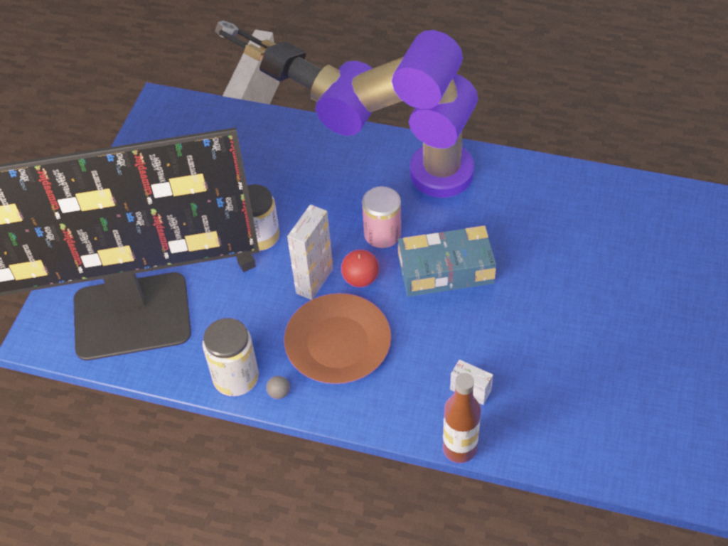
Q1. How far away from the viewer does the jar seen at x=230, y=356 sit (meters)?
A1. Close to 1.9 m.

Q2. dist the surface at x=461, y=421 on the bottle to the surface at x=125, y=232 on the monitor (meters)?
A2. Somewhere around 0.67 m.

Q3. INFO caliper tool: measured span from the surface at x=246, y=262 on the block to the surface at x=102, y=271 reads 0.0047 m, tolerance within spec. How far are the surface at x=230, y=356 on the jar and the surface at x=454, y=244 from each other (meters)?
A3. About 0.5 m, straight-line.

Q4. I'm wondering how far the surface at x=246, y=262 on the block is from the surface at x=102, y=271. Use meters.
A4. Roughly 0.29 m. The 0.0047 m figure must have the wrong number or unit.

